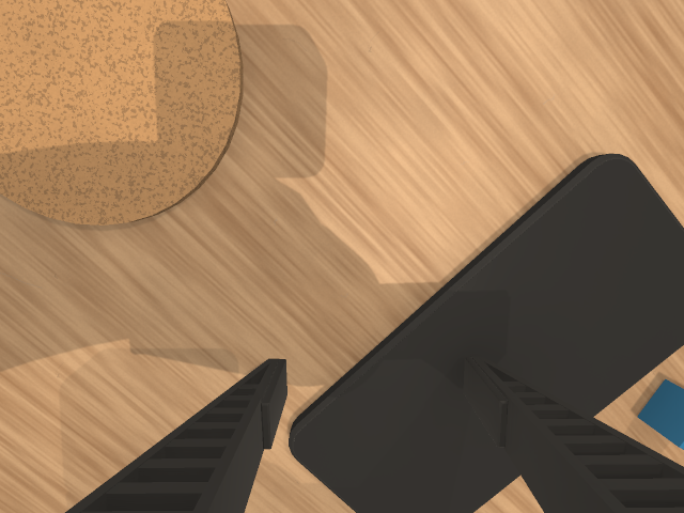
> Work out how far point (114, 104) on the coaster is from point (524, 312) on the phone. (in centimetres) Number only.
15.4
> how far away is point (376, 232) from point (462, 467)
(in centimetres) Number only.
9.6
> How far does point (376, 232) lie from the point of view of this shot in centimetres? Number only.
12.4
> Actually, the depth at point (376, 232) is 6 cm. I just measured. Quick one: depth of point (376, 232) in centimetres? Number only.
6
